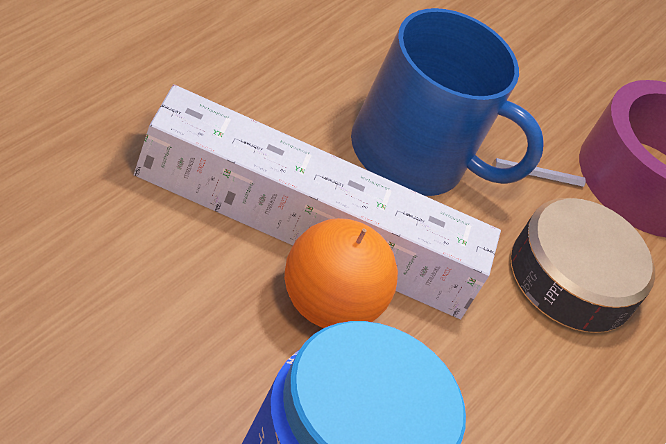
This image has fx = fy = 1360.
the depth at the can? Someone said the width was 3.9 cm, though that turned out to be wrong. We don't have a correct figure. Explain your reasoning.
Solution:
True span ≈ 8.3 cm
Endpoints: (525, 225), (639, 305)
Span in pixels = √((639 − 525)² + (305 − 225)²) = 139 px
Distance from the camera = focal length × true span / span in pixels = 1360 × 8.3 / 139 = 81.2 cm
